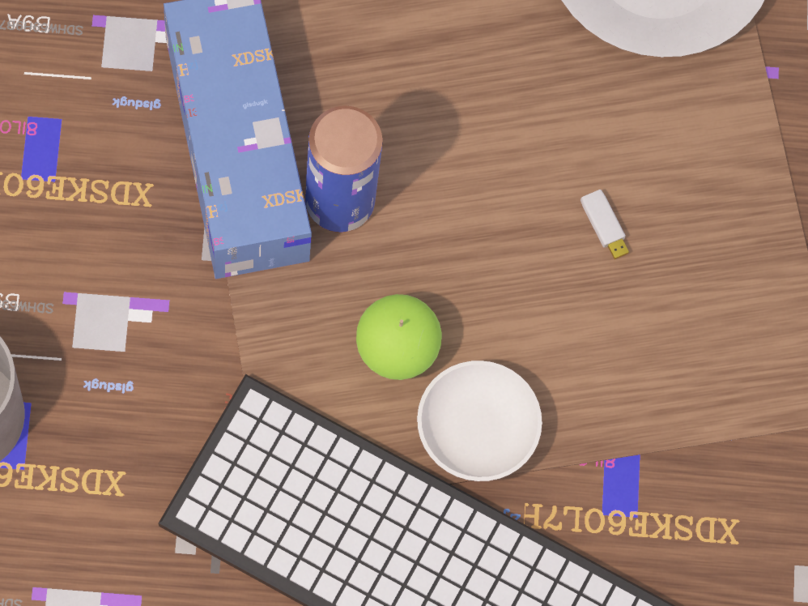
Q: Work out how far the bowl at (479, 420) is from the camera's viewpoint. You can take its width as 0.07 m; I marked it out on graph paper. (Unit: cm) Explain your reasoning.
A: True size = 7.0 cm, as given
Opposite edges: (423, 393), (534, 448)
Size in the image = √((534 − 423)² + (448 − 393)²) = 124 px
Focal length ≈ 2960 px
Distance from the camera = focal length × true size / size in the image = 2960 × 7.0 / 124 = 167.1 cm
